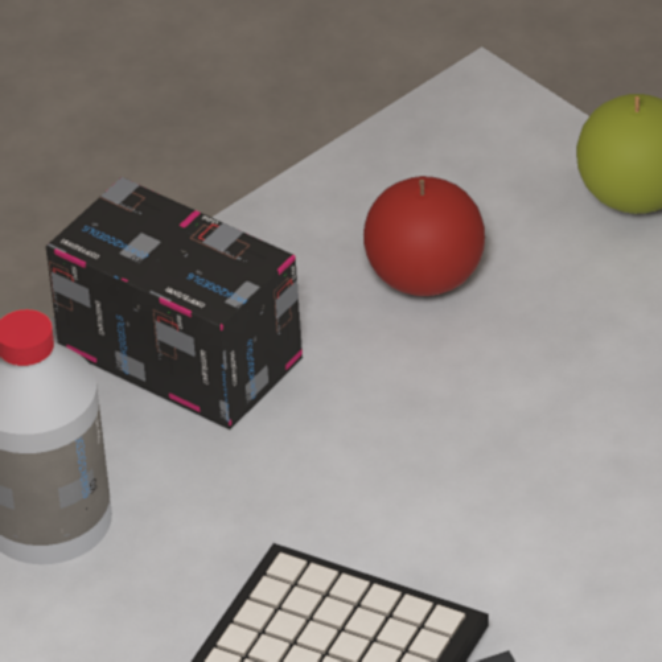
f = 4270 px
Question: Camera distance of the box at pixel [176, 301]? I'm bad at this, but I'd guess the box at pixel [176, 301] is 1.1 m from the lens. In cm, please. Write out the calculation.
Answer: Actual size ≈ 10.5 cm
Edge pixels: (135, 383), (213, 219)
Size in the image = √((213 − 135)² + (383 − 219)²) = 182 px
Distance from the camera = focal length × actual size / size in the image = 4270 × 10.5 / 182 = 246.3 cm
